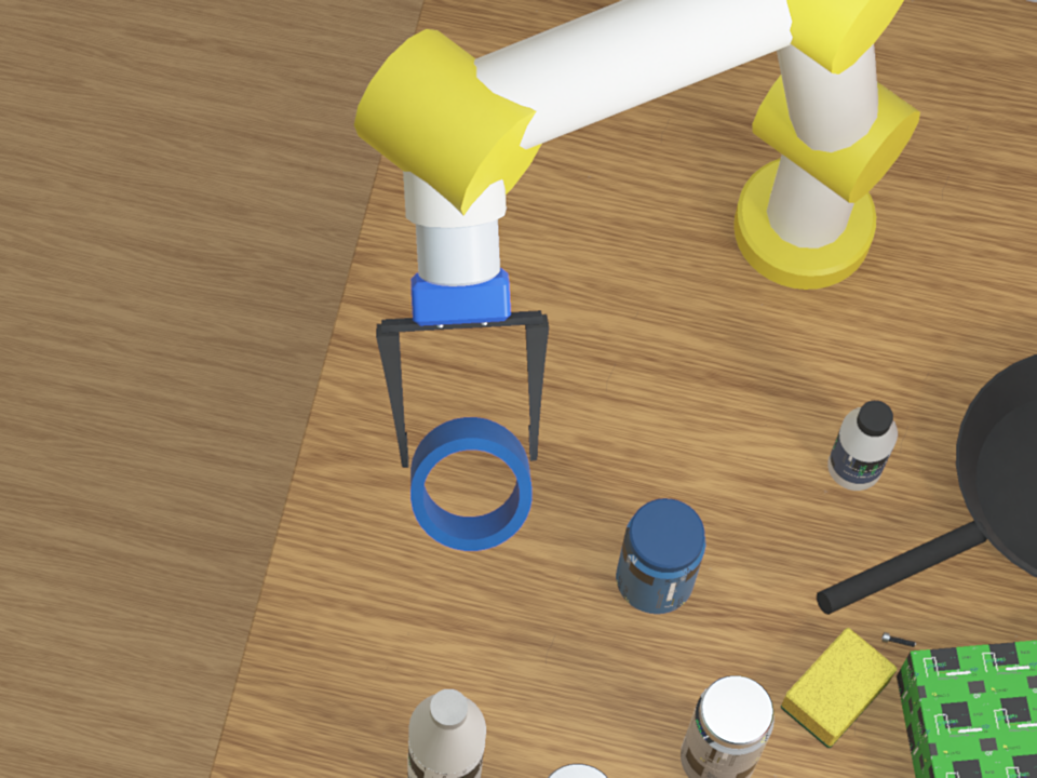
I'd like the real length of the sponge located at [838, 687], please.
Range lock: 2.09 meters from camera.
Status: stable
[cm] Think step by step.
Depth: about 209.0 cm (as stated)
Edge pixels: (802, 727), (873, 648)
Size in pixels = sqrt((873 - 802)^2 + (727 - 648)^2) = 106 px
Focal length: about 2500 px
Actual size = depth * size in pixels / focal length = 209.0 * 106 / 2500 = 8.9 cm
